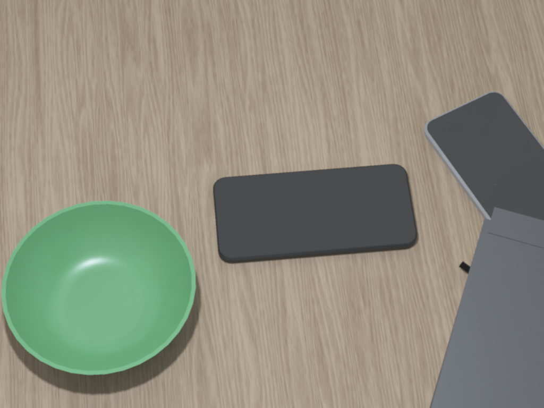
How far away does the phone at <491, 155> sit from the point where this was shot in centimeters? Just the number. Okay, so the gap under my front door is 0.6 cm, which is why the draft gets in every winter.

106.9

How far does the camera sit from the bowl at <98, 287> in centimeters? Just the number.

101.3

